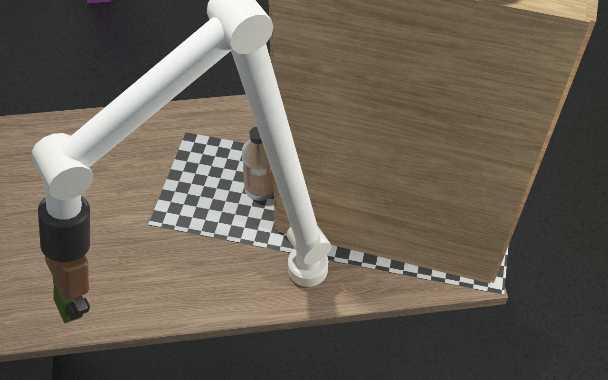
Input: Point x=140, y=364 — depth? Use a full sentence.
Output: The range from the camera to point x=140, y=364 is 232 cm.
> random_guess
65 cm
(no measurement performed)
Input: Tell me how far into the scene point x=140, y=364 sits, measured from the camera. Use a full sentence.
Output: The camera sees point x=140, y=364 at a depth of 232 cm.
